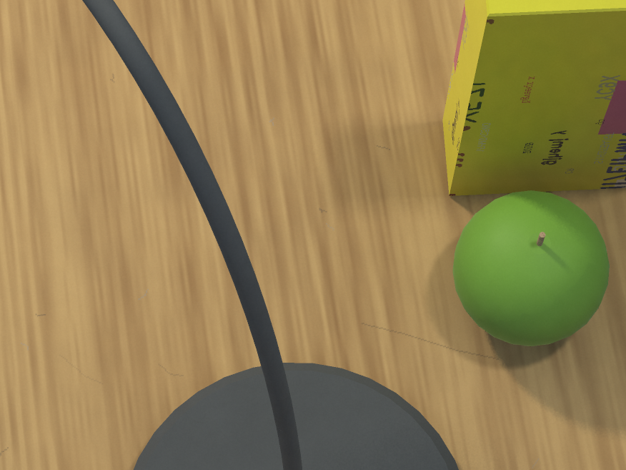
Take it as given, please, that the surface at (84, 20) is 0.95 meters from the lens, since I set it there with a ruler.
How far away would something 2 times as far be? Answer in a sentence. That would be 1.9 meters.
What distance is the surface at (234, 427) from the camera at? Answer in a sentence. The camera is 0.862 meters from the surface at (234, 427).
